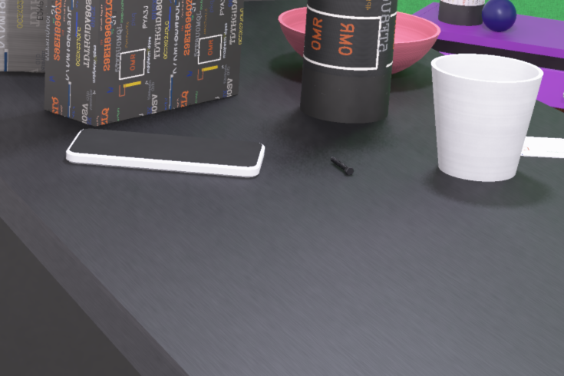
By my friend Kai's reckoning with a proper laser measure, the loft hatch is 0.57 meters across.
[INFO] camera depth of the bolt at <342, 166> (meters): 1.34
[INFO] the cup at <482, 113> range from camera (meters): 1.32
